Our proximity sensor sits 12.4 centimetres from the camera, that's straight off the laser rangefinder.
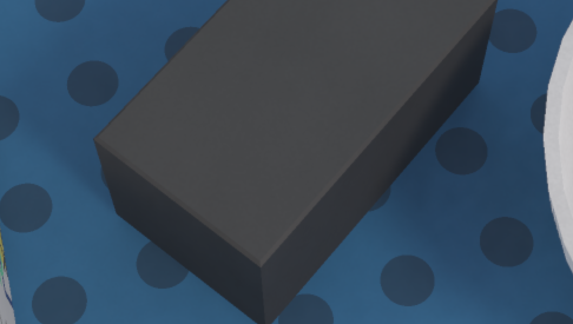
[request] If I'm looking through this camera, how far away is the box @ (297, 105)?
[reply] 30.6 centimetres
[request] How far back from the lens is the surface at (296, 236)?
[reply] 30 centimetres
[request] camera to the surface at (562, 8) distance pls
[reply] 36.2 centimetres
